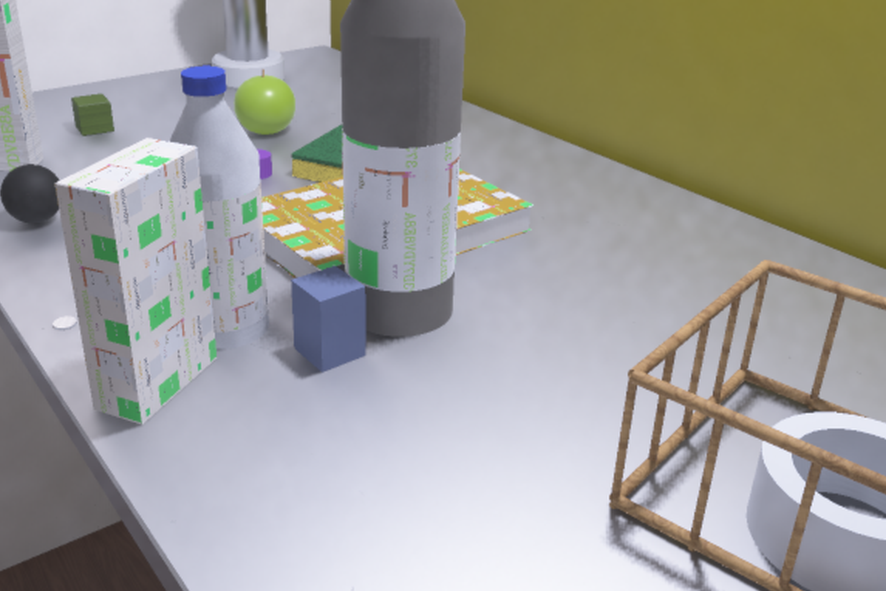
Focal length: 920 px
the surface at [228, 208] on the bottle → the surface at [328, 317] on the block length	0.105 m
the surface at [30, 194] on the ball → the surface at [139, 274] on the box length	0.339 m
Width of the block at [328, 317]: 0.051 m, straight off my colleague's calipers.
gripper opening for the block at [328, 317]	0.051 m
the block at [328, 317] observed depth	0.629 m
